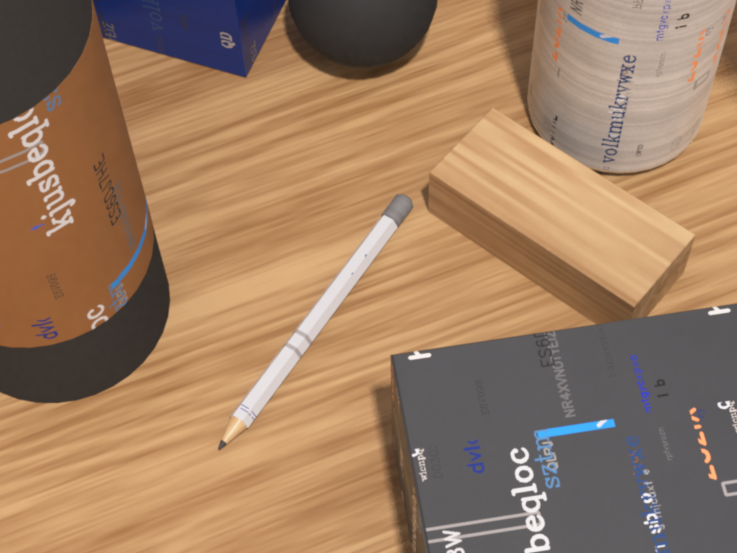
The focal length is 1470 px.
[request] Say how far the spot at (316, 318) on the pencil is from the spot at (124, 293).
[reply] 7.1 cm.
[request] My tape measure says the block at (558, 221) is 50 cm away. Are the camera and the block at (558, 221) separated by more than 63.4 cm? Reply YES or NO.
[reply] NO.
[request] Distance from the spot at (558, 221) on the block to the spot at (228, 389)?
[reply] 12.5 cm.
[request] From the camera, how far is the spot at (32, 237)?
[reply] 41.4 cm.
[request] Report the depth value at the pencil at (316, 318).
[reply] 50.3 cm.
